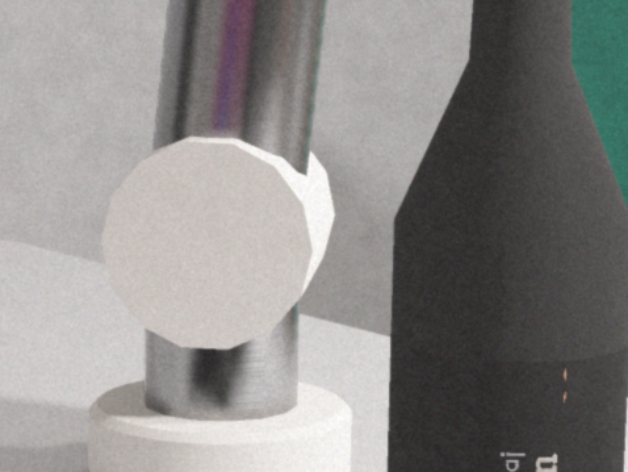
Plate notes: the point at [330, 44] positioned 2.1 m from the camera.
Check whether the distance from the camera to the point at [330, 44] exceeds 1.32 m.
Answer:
yes
